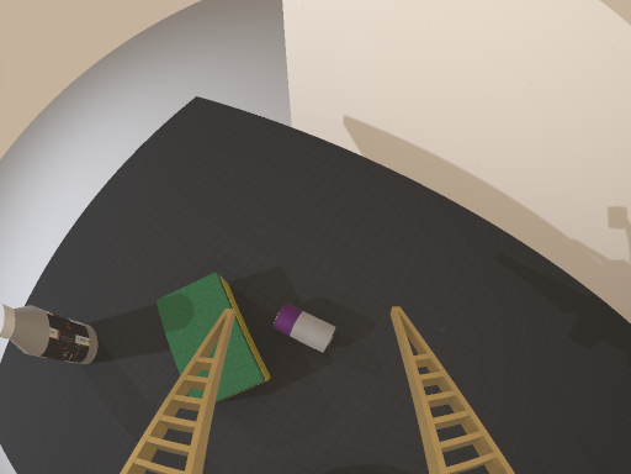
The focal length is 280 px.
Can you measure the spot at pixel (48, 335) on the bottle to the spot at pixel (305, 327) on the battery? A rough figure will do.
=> It's about 25 cm.
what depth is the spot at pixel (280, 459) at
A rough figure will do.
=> Somewhere near 19 cm.
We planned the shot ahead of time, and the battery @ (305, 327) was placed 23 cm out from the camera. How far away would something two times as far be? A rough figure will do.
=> Going by the figure you gave, it's 46 cm.
